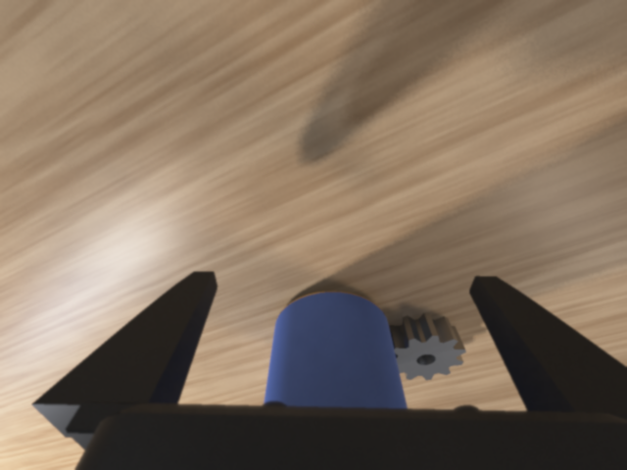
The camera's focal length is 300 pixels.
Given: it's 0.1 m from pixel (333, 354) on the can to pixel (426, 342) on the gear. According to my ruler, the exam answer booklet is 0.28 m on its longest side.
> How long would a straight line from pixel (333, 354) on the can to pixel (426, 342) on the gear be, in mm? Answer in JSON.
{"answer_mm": 100}
